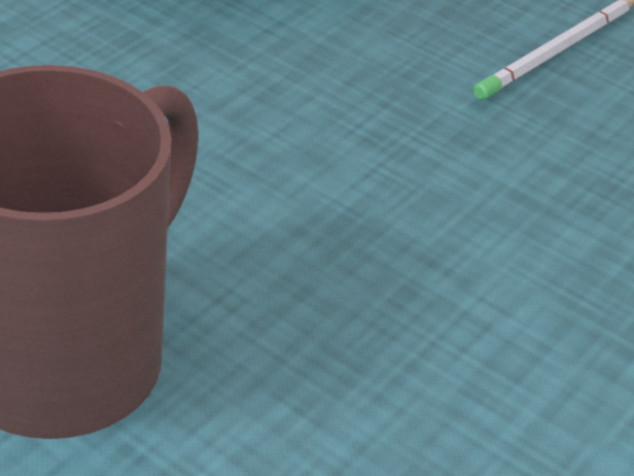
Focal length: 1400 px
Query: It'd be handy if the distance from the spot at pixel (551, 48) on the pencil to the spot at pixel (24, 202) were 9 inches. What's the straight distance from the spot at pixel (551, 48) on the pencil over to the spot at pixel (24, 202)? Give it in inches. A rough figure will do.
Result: 10
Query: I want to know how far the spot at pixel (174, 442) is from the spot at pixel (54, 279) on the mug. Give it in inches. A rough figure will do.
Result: 3
